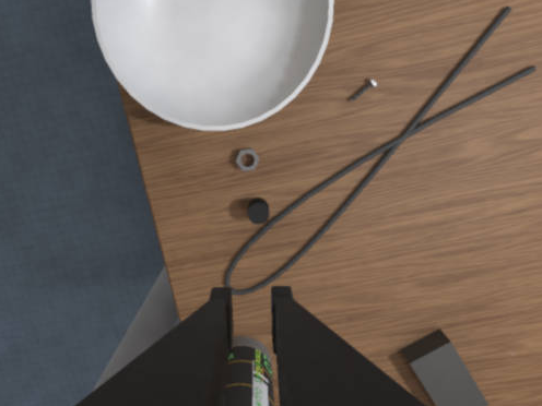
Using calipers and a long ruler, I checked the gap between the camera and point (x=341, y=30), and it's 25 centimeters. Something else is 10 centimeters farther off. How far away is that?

35 centimeters.

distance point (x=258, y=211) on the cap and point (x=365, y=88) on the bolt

9.7 centimeters.

